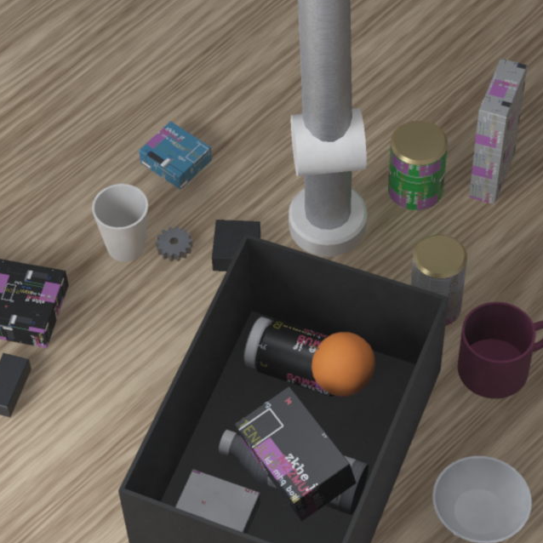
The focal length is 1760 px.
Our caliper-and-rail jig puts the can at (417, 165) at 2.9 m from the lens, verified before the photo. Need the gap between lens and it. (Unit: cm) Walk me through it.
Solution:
Depth = 290.0 cm (from the question)
No estimate is needed, so the answer is 290.0 cm.
